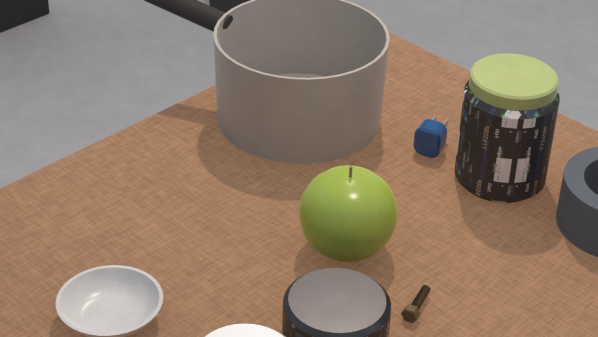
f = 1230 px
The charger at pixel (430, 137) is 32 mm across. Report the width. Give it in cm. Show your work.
True span = 3.2 cm (from the question)
There's nothing to calculate: the width is 3.2 cm.
